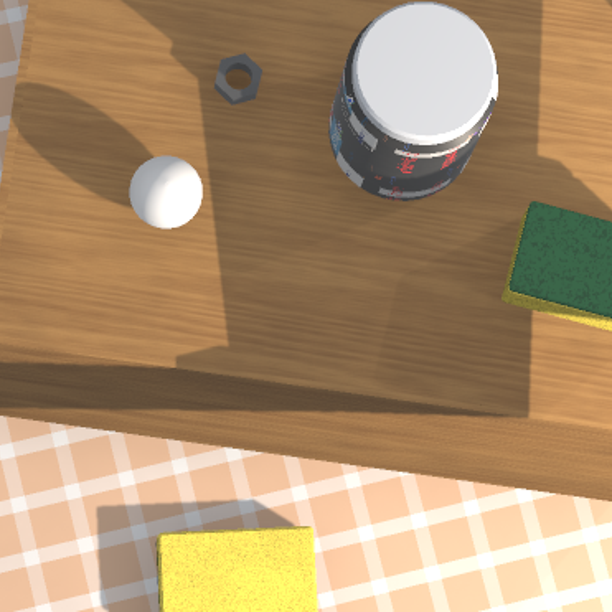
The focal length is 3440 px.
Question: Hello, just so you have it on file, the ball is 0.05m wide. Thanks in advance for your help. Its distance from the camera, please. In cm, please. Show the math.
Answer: Real span ≈ 5.0 cm, as given
Edges: (131, 192), (202, 192)
Apparent span = 202 - 131 = 71 px
Depth = focal length * real span / apparent span = 3440 * 5.0 / 71 = 242.3 cm
